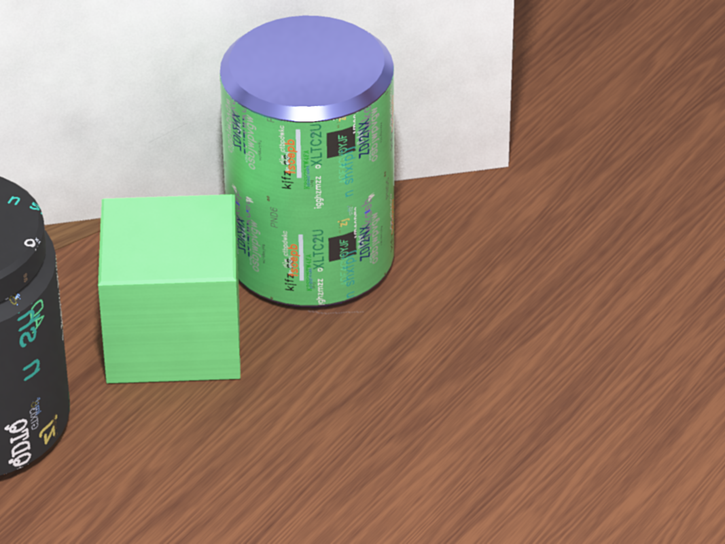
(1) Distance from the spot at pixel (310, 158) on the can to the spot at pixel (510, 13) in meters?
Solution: about 0.14m
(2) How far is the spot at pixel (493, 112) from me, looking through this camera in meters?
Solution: about 1.33m
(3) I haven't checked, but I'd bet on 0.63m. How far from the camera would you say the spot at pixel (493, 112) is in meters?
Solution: about 1.33m
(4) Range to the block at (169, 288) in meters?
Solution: about 1.21m
